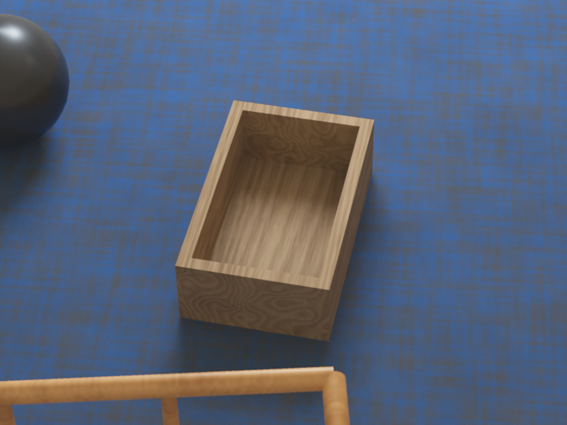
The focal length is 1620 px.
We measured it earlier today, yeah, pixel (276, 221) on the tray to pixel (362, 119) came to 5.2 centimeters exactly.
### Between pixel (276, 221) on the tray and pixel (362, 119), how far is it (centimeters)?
5.2 centimeters

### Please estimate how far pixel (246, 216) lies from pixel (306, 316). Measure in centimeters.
6.4 centimeters

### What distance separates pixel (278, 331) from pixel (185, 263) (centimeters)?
4.4 centimeters

